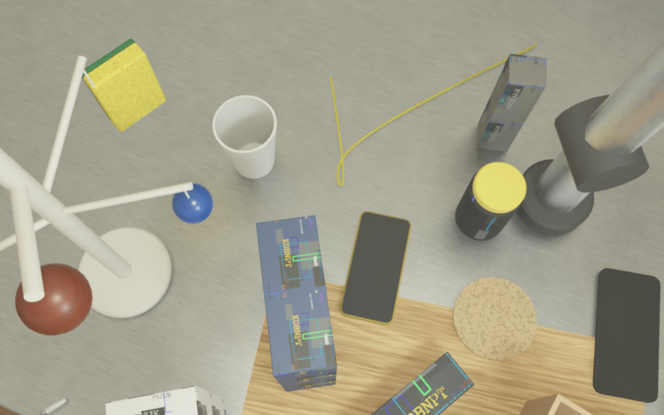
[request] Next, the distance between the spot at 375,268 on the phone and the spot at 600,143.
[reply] ~12.3 inches
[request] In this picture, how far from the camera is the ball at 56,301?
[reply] ~19.7 inches
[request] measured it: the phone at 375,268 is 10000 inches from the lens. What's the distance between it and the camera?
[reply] I think there's been a mix-up: it looks like 33.5 inches, not 10000 inches.
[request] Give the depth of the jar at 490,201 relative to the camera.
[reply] ~30 inches
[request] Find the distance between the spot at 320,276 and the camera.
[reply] ~25.6 inches
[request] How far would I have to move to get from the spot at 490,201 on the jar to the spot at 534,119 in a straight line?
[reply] ~9.1 inches
